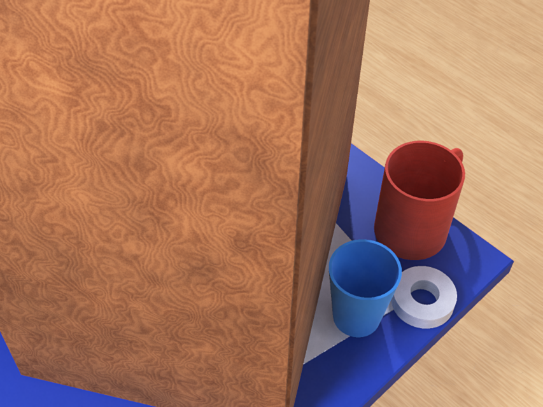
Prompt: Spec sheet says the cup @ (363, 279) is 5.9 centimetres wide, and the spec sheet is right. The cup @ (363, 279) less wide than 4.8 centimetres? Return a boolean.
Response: False

